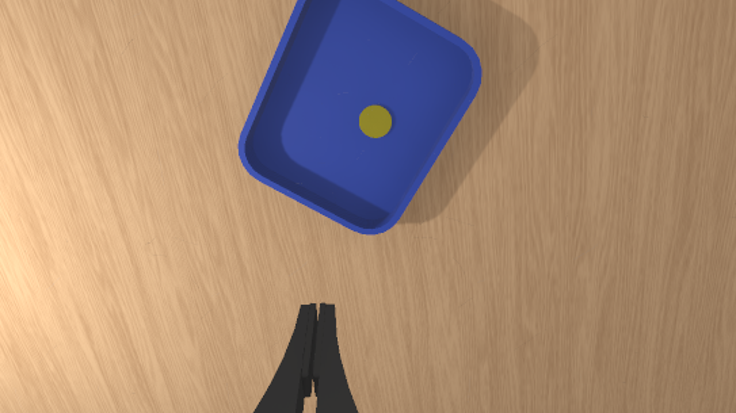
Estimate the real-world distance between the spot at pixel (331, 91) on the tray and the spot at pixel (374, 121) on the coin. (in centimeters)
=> 4.1 cm.
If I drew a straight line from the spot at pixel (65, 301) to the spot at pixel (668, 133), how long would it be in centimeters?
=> 56.5 cm.
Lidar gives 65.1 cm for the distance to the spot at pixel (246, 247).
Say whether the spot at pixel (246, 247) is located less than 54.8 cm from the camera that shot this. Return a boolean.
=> False
